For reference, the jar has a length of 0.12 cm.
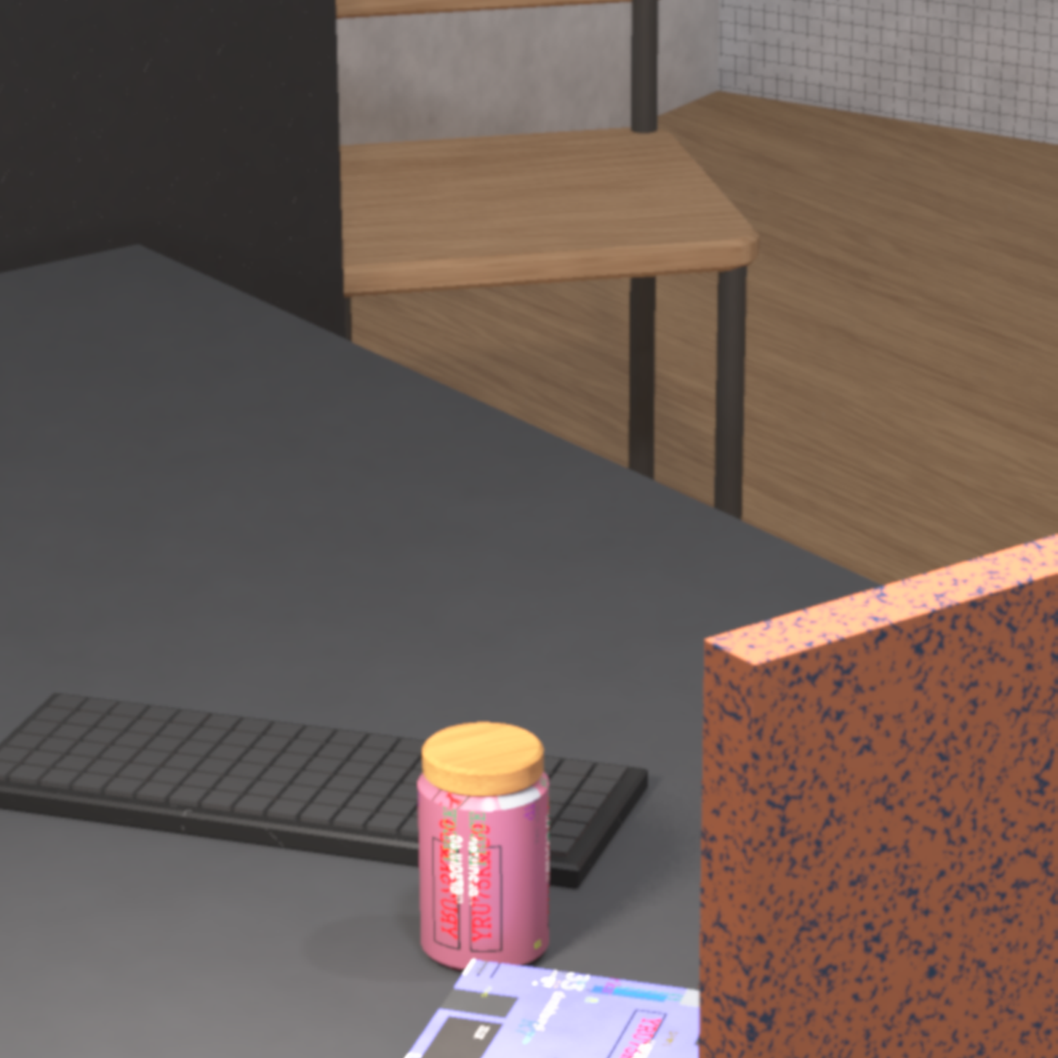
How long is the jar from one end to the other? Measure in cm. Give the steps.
0.12 cm can't be right, so I'll go by the picture.
Depth ≈ 189.0 cm
Opposite edges: (483, 724), (483, 959)
Span in pixels = 959 - 724 = 235 px
Focal length ≈ 3800 px
True span = depth · span in pixels / focal length = 189.0 · 235 / 3800 = 11.7 cm
